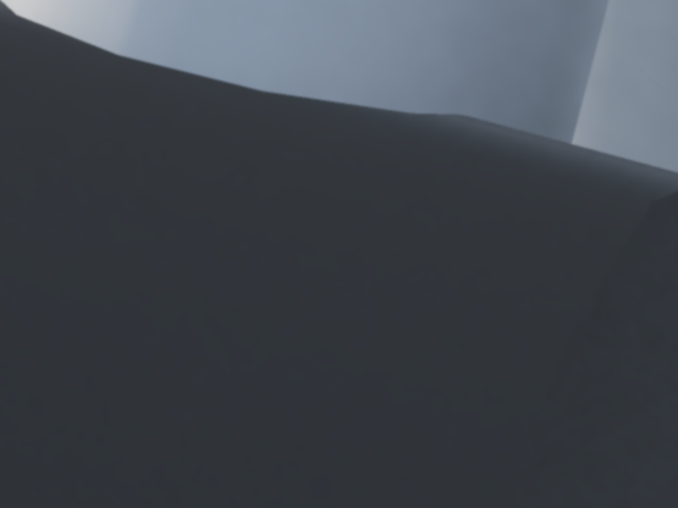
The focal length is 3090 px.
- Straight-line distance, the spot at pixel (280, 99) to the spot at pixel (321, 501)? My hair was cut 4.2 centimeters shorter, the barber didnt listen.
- The distance is about 4.9 centimeters.
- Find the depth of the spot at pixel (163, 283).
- That's 28.5 centimeters.
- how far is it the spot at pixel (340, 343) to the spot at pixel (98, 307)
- My estimate is 2.3 centimeters.
